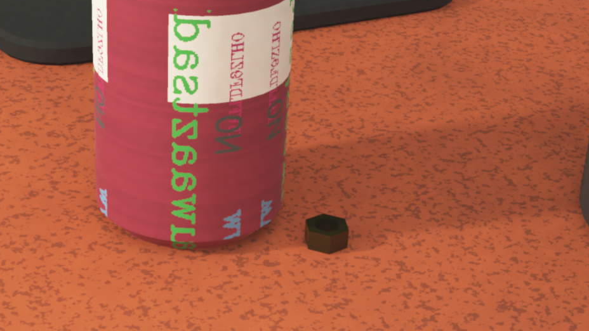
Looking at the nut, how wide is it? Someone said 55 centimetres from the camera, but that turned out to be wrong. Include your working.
Depth ≈ 43.0 cm
Edges: (304, 232), (348, 235)
Size in pixels = √((348 - 304)² + (235 - 232)²) = 44 px
Focal length ≈ 1360 px
Real size = depth × size in pixels / focal length = 43.0 × 44 / 1360 = 1.4 cm
